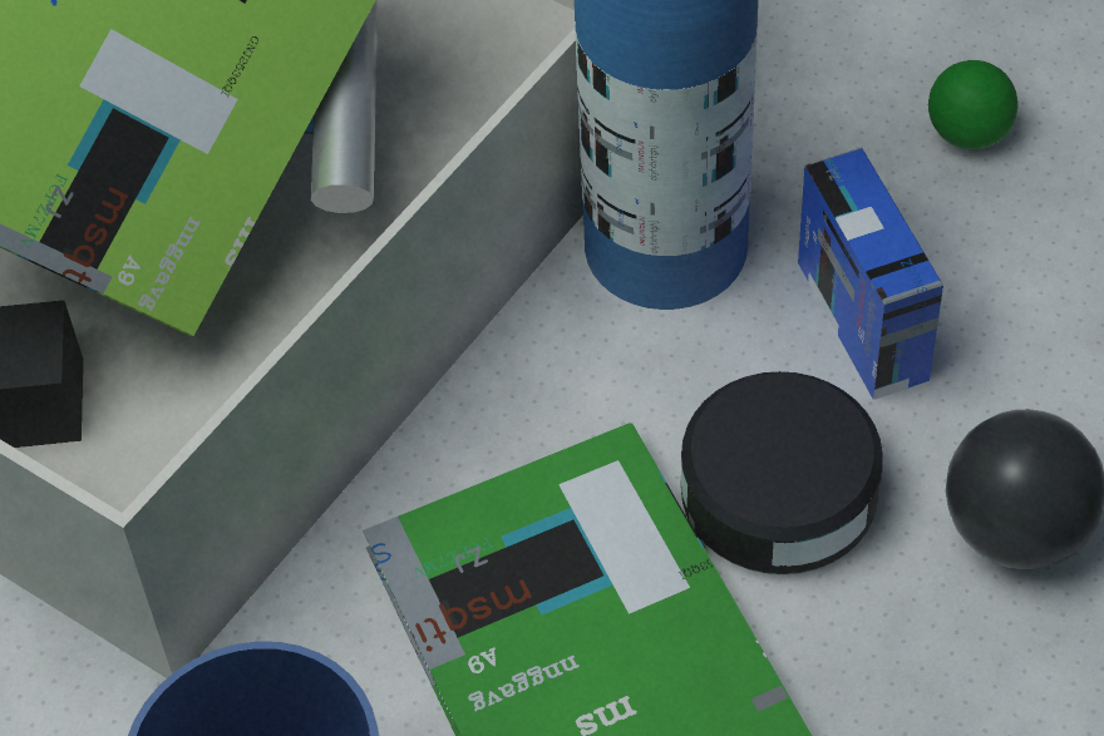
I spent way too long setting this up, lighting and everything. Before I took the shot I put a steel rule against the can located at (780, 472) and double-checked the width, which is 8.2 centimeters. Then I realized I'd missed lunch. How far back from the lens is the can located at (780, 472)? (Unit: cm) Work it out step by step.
Physical span ~ 8.2 cm, as given
Endpoints: (681, 472), (881, 472)
Apparent span = 881 - 681 = 200 px
Focal length ~ 2440 px
Distance from the camera = focal length * physical span / apparent span = 2440 * 8.2 / 200 = 100.0 cm
